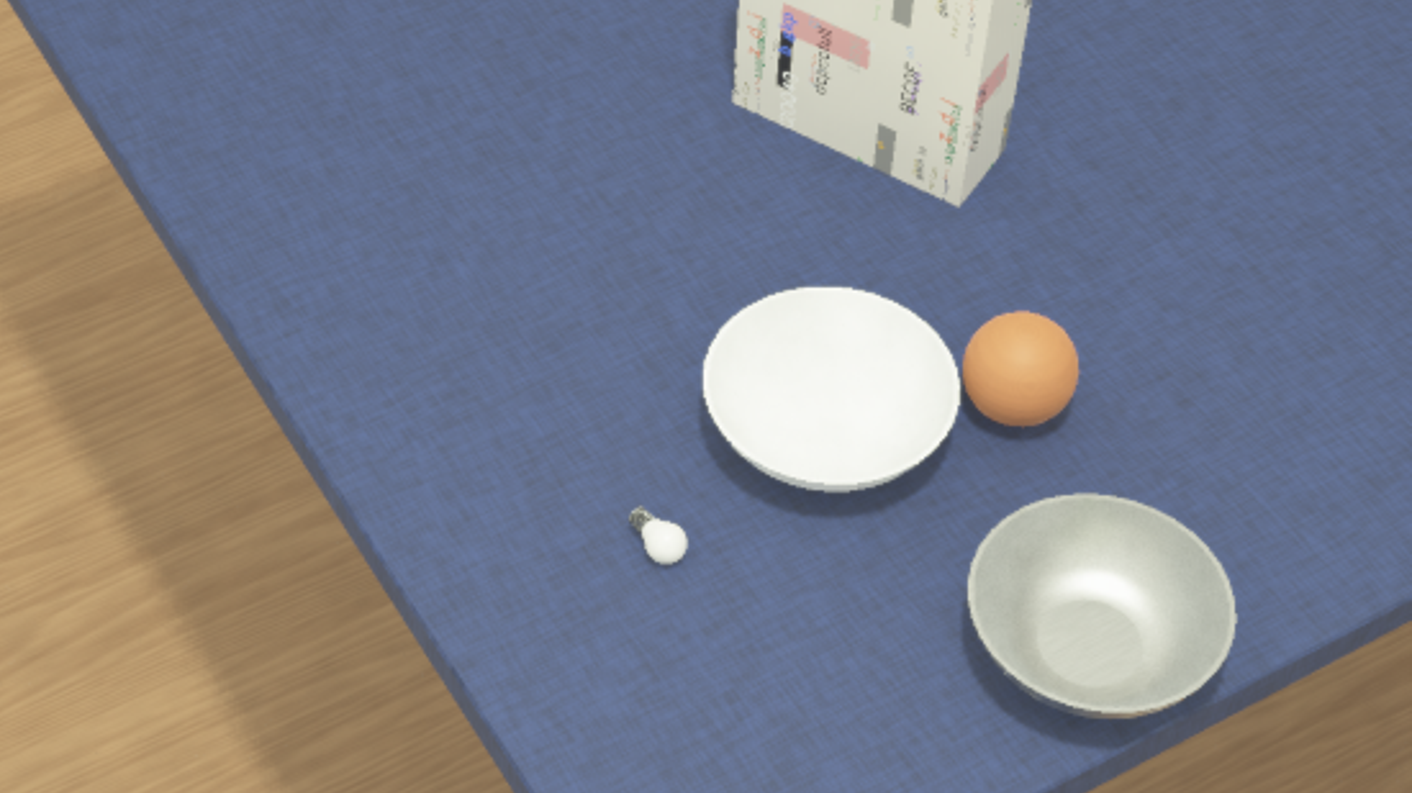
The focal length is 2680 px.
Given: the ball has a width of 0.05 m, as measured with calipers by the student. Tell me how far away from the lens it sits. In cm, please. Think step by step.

Physical size = 5.0 cm (as stated)
Opposite edges: (964, 369), (1076, 369)
Size in the image = 1076 - 964 = 112 px
Depth = focal length · physical size / size in the image = 2680 · 5.0 / 112 = 119.6 cm
